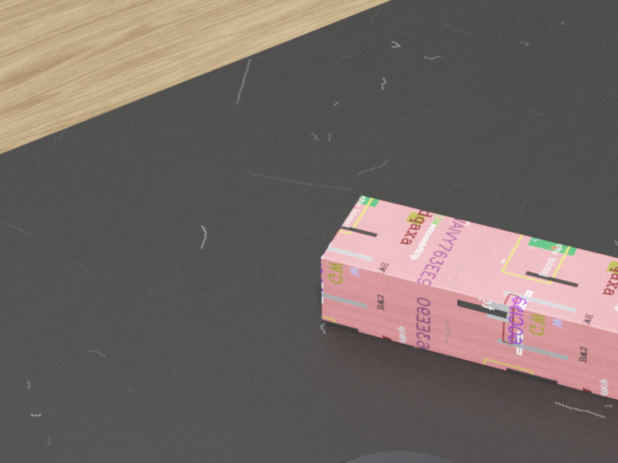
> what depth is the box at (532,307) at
About 982 millimeters.
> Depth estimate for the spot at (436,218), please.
It's about 1027 millimeters away.
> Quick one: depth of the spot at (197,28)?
I'd estimate 2764 millimeters.
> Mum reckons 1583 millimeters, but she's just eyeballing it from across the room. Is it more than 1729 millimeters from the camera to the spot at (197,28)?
Yes.
